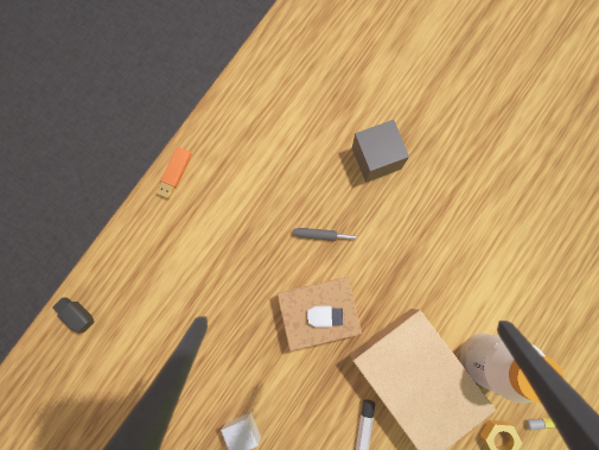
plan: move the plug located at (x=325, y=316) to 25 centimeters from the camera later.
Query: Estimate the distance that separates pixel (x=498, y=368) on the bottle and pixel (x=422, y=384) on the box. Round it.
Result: Approx. 6 centimeters.
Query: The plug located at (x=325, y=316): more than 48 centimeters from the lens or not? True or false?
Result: False.
